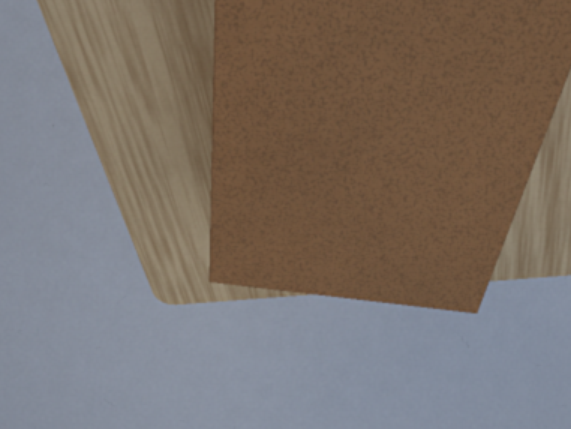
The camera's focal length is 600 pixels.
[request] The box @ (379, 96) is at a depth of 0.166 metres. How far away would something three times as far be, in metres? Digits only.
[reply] 0.498
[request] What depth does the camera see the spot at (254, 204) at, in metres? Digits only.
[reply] 0.19
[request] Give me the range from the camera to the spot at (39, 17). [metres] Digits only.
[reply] 0.246
